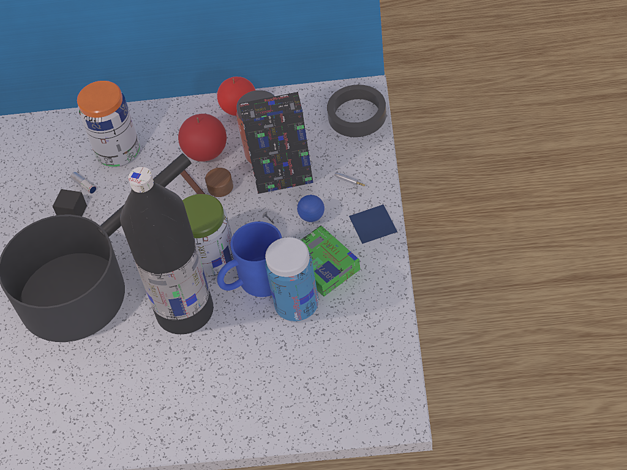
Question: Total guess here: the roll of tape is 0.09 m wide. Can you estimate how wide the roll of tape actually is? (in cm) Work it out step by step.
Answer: Depth ≈ 190.3 cm
Edge pixels: (328, 113), (385, 108)
Size in pixels = √((385 − 328)² + (113 − 108)²) = 57 px
Focal length ≈ 1150 px
Actual size = depth × size in pixels ÷ focal length = 190.3 × 57 ÷ 1150 = 9.4 cm
